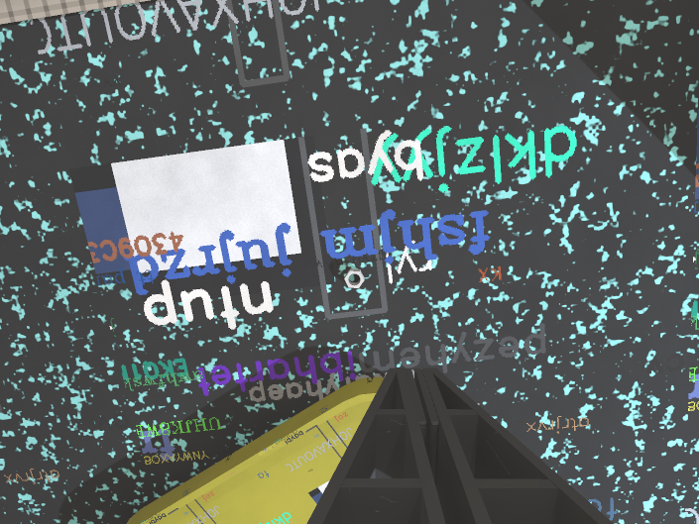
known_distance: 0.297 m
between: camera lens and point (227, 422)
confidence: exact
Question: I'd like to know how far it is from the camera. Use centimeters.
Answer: From what you told me, 29.7 centimetres.

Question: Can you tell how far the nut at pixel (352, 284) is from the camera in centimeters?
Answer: The camera is 27 centimetres from the nut at pixel (352, 284).

